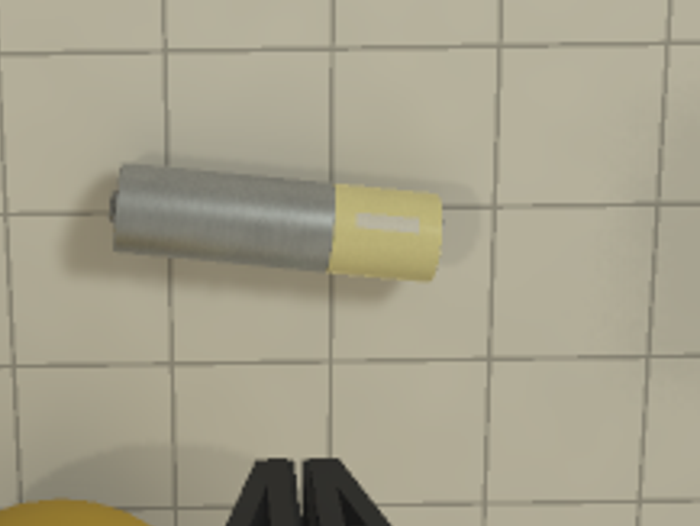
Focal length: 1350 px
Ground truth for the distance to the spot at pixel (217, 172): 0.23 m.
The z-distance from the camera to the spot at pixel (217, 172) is 0.23 m.
